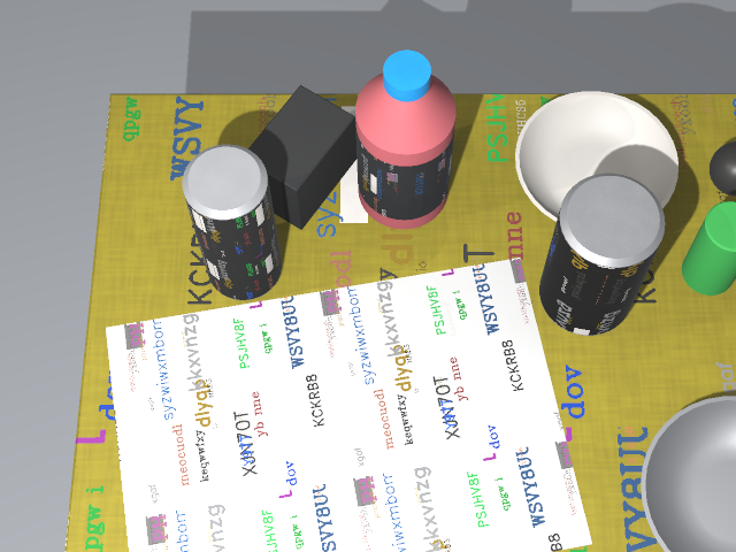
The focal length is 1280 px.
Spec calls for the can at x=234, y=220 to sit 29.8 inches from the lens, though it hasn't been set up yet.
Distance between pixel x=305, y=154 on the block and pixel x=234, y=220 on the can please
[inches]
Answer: Approximately 4.4 inches
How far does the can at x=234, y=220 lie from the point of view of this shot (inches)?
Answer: Approximately 31.1 inches
